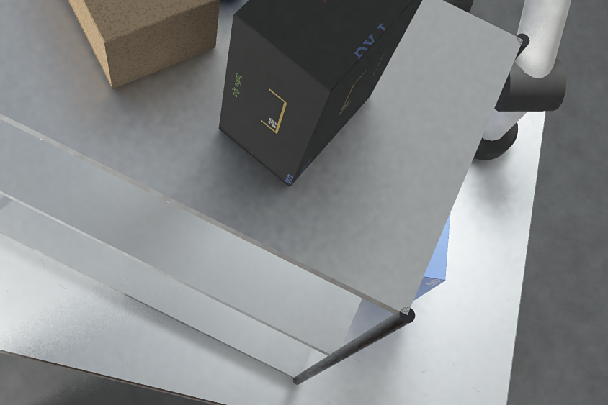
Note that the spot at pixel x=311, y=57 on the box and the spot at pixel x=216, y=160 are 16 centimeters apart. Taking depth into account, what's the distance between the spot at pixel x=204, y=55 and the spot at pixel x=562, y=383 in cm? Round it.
About 144 centimeters
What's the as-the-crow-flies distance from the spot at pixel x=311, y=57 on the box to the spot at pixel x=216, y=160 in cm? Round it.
16 centimeters
